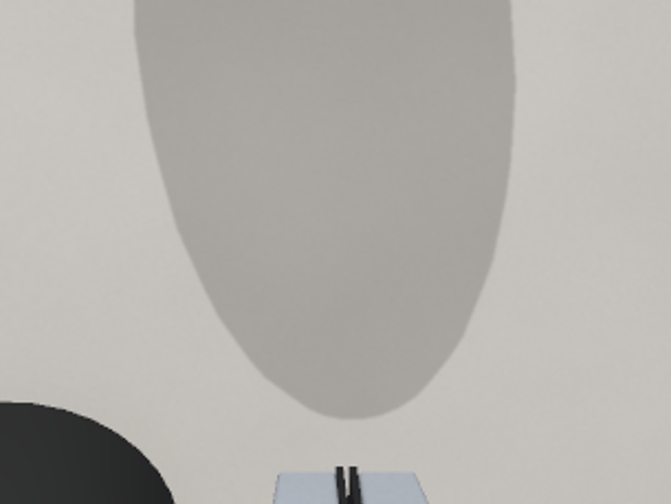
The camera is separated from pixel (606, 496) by 14.5 cm.
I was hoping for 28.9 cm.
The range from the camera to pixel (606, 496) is 14.5 cm.
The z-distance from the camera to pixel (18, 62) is 10.4 cm.
